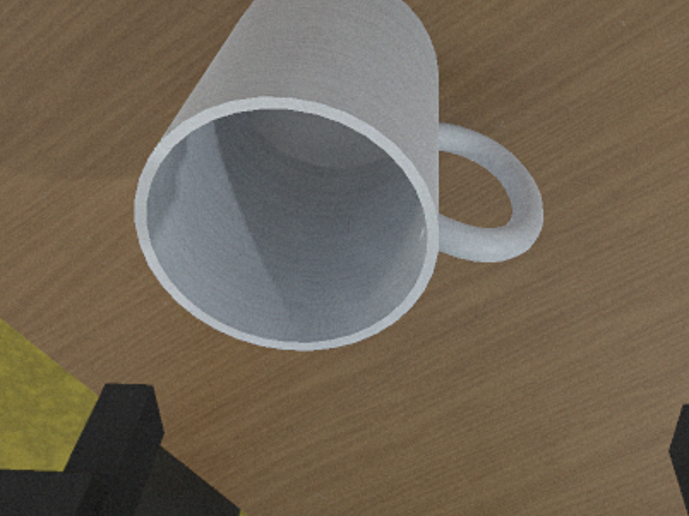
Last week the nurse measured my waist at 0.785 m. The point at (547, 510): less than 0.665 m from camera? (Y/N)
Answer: Y
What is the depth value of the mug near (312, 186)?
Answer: 0.295 m
